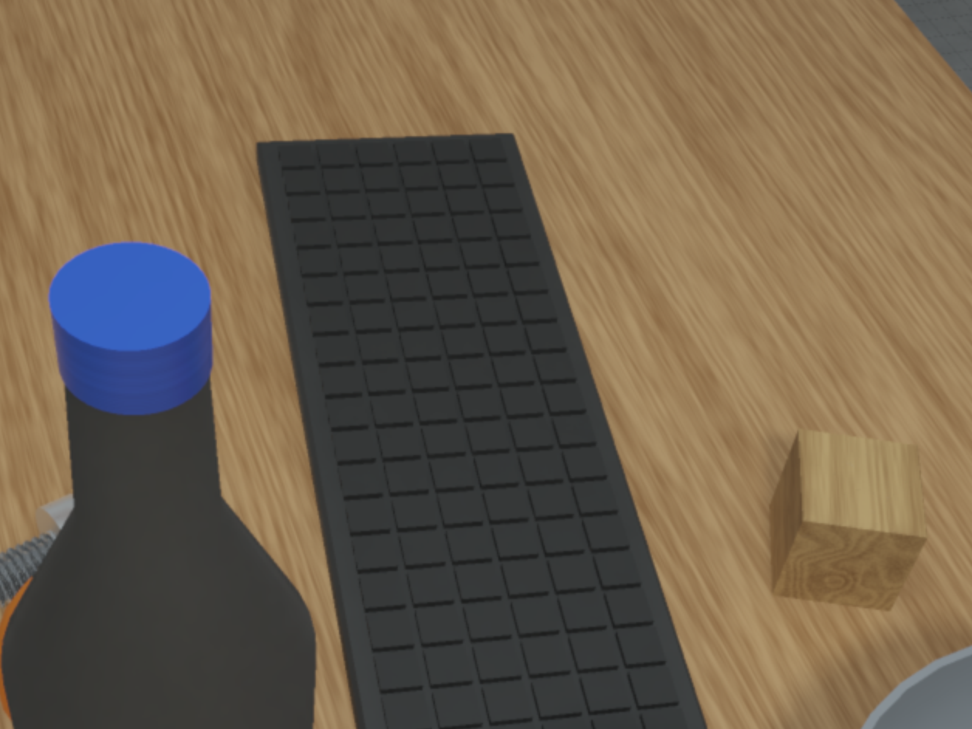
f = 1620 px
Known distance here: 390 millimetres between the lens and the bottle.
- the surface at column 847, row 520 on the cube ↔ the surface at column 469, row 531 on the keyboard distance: 160 millimetres
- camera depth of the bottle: 390 millimetres
